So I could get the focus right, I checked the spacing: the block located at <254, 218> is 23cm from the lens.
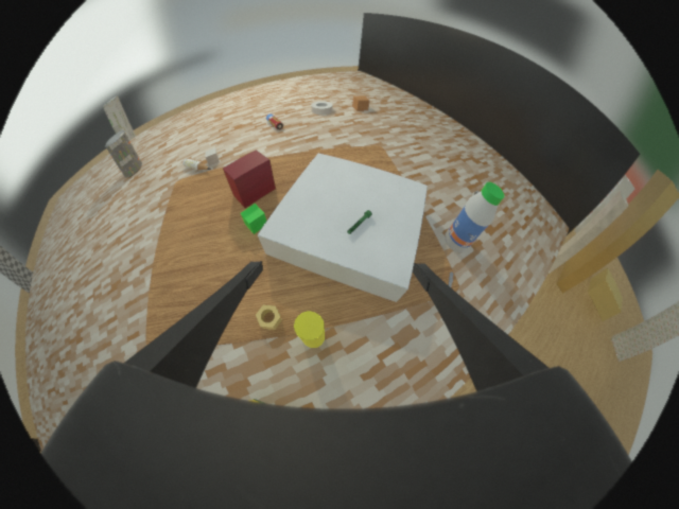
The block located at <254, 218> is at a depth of 23cm.
